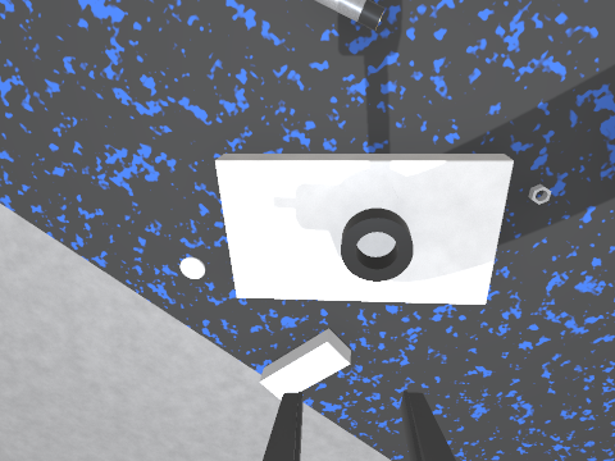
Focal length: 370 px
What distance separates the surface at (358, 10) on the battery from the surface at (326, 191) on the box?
It's about 12.1 cm.
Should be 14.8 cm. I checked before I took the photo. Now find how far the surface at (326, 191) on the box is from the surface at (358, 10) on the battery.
According to the information above, 14.8 cm.
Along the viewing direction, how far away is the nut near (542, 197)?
That's 33.7 cm.
